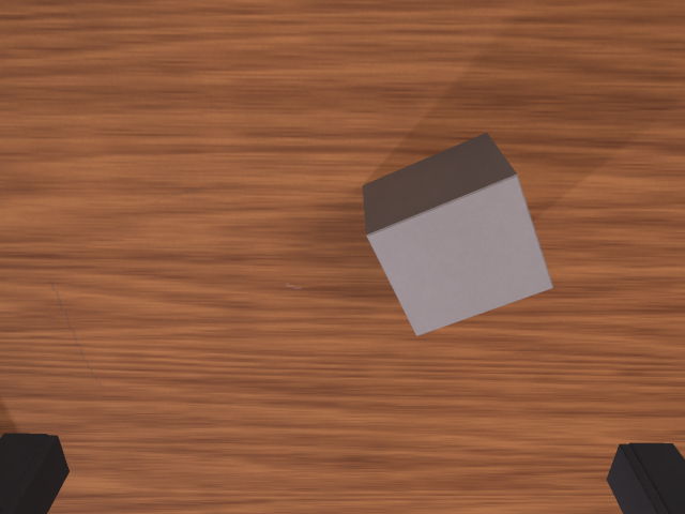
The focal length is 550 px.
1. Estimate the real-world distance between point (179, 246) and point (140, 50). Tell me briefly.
~54 millimeters
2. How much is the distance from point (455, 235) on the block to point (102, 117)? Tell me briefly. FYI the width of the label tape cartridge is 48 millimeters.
roughly 93 millimeters
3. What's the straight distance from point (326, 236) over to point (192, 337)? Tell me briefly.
Approximately 57 millimeters.
